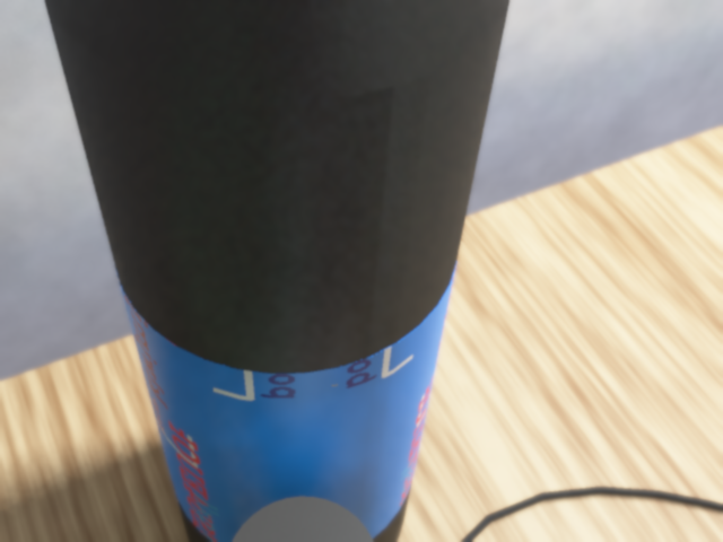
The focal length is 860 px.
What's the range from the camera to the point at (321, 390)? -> It's about 0.201 meters away.
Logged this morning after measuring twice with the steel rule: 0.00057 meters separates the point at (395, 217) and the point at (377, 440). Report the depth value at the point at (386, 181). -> Its depth is about 0.155 meters.
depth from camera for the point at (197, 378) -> Close to 0.204 meters.
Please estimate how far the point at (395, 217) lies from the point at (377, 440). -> I think there's been a mix-up: it looks like 0.089 meters, not 0.00057 meters.
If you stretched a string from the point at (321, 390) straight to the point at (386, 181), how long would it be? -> My estimate is 0.065 meters.
